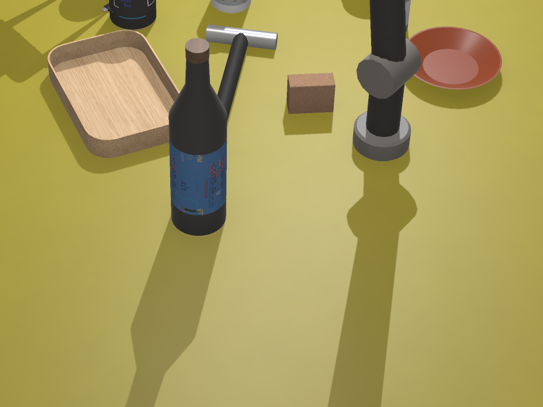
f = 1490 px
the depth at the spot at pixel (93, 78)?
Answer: 2.26 meters
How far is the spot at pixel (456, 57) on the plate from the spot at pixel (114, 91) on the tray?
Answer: 0.53 meters
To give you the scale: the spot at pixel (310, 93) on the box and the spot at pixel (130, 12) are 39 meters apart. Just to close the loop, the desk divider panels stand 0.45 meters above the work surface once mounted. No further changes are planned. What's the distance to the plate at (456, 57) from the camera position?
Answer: 2.32 meters
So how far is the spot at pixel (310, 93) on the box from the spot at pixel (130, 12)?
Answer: Roughly 0.33 meters. The 39 meters figure must have the wrong number or unit.
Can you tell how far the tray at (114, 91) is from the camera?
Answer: 2.24 meters
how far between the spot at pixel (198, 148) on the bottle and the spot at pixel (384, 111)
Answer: 0.32 meters
